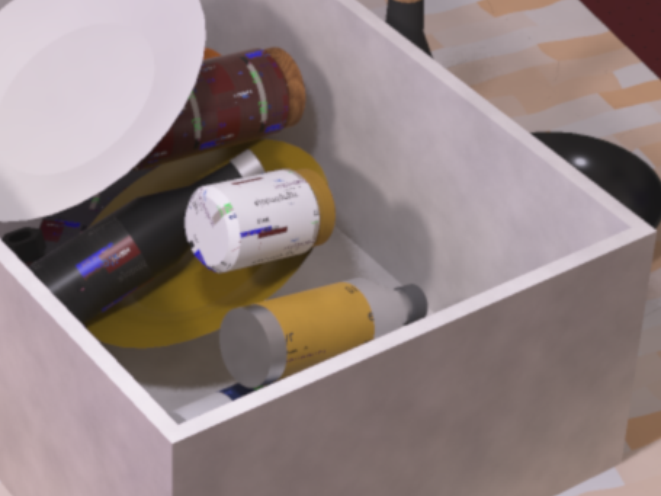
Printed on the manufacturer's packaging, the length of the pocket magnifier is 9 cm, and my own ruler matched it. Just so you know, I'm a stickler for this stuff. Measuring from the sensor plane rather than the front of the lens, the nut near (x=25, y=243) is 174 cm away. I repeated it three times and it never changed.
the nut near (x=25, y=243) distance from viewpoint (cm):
174
